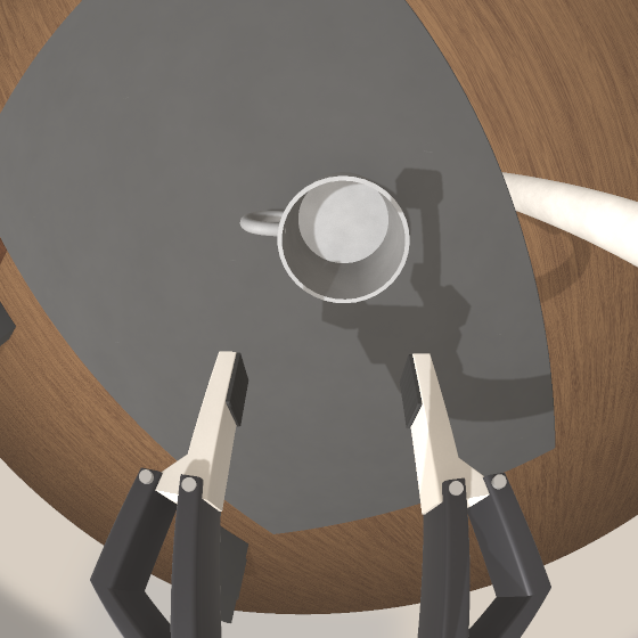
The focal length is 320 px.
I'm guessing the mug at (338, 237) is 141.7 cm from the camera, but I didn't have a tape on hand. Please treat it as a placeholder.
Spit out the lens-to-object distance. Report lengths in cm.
Estimated at 28.9 cm.
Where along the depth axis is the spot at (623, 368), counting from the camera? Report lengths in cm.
Roughly 103.4 cm.
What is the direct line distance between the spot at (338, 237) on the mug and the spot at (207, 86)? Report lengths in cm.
19.3 cm
